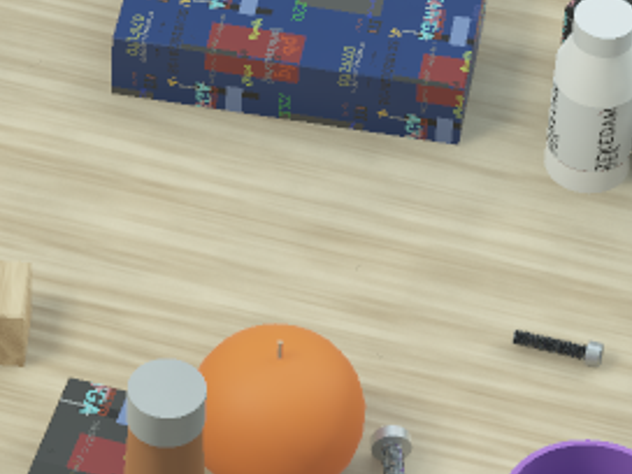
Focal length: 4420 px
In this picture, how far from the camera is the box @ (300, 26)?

2.19 m

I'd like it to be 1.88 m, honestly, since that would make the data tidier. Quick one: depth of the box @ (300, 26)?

2.19 m

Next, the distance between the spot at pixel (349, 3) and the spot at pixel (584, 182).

0.15 m

